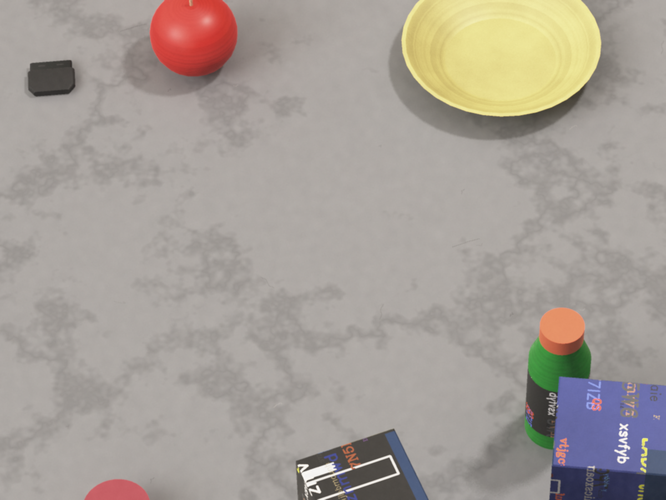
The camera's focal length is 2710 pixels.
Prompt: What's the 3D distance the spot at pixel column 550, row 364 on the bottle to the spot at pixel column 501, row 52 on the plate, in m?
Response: About 0.38 meters

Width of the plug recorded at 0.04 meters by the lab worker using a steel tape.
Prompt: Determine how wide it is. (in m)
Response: 0.04 meters

